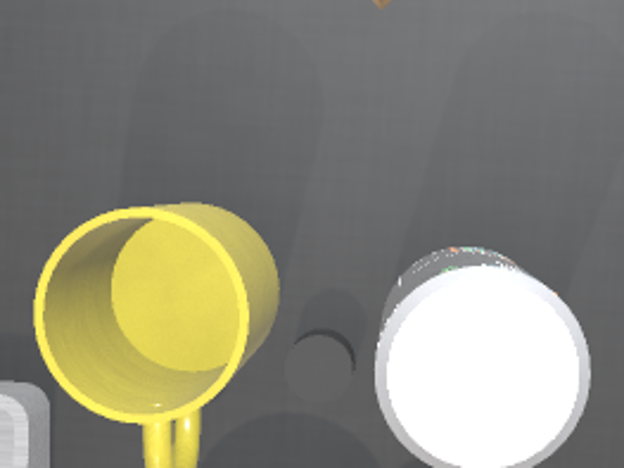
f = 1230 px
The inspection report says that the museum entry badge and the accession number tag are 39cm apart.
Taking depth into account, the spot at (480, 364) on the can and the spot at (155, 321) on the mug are 17.1cm apart.
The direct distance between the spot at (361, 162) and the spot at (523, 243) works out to 7.2cm.
